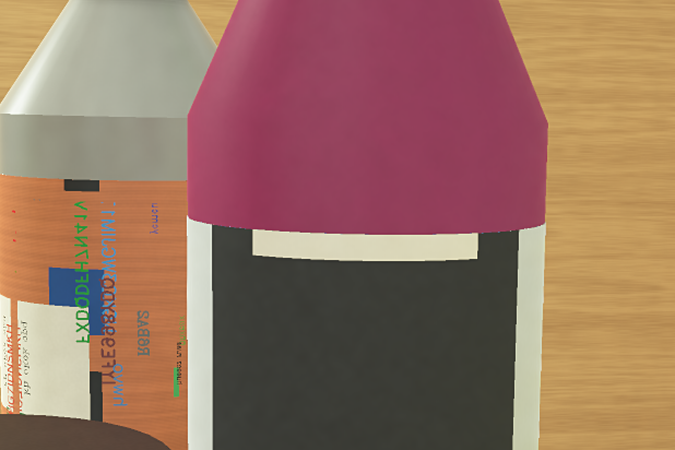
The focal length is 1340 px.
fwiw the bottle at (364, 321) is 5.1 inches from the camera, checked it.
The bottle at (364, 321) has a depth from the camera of 5.1 inches.
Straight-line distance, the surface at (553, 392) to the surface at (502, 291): 77.2 inches.
